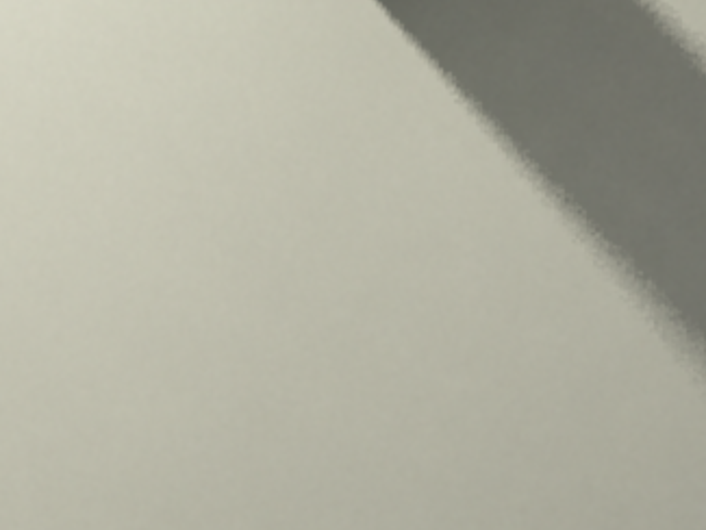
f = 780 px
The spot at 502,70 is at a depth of 23.6 centimetres.
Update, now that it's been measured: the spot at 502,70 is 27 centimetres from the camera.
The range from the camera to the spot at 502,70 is 27 centimetres.
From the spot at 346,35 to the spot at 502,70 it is 5.4 centimetres.
